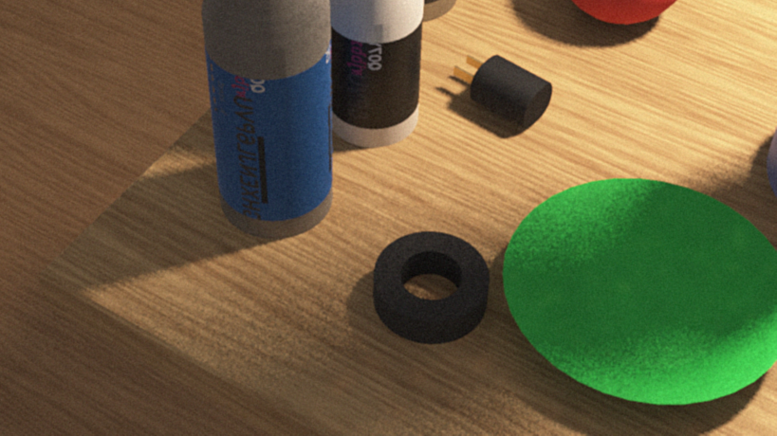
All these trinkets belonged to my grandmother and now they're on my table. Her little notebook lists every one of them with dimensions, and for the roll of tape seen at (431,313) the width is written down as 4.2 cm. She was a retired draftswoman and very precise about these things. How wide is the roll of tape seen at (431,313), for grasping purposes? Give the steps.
True size ≈ 4.2 cm (as stated)
So the width is 4.2 cm.
